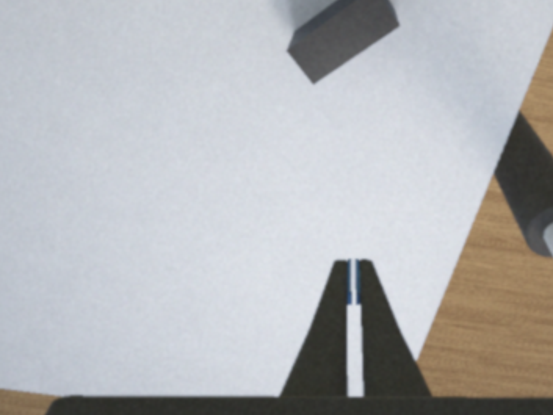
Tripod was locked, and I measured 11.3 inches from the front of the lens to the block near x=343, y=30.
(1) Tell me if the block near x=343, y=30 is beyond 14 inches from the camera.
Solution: no
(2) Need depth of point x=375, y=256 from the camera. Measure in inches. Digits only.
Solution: 18.7
